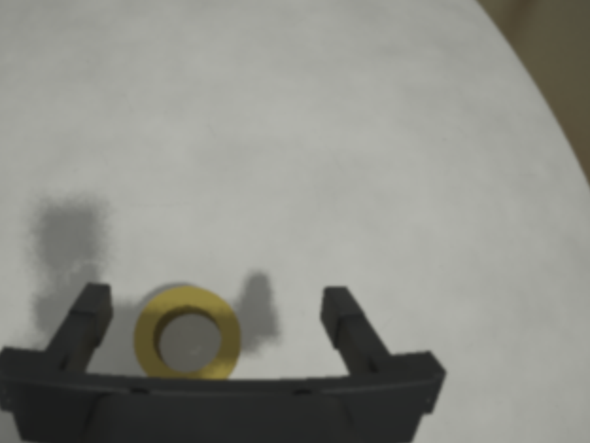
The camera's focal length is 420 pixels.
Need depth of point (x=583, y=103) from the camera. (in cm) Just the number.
179
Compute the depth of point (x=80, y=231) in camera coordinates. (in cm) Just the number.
21.7
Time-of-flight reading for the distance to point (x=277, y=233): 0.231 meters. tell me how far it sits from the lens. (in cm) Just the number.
23.1
